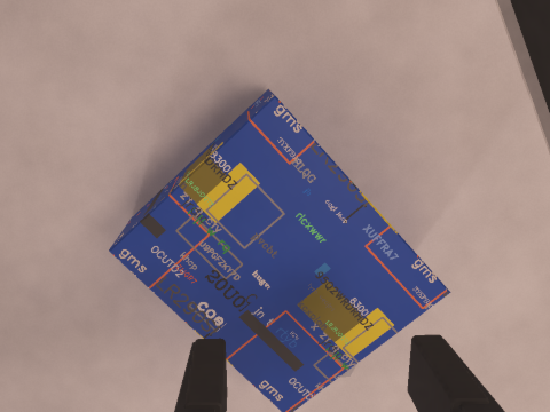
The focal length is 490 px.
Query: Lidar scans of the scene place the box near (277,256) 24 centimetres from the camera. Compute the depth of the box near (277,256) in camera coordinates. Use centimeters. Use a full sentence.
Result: The distance from the camera to the box near (277,256) is 24 centimetres.
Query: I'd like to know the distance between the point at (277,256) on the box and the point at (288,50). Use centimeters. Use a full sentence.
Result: Between the point at (277,256) on the box and the point at (288,50), the distance is 11.1 centimetres.
